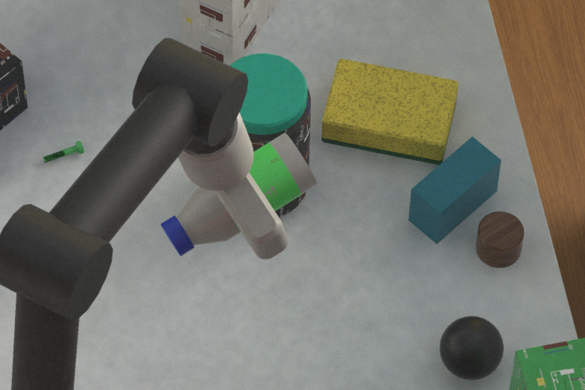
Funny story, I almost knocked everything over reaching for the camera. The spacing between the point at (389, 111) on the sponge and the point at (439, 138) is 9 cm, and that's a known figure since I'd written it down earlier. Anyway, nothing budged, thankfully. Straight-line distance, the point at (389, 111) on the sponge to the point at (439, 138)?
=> The answer is 9 cm.
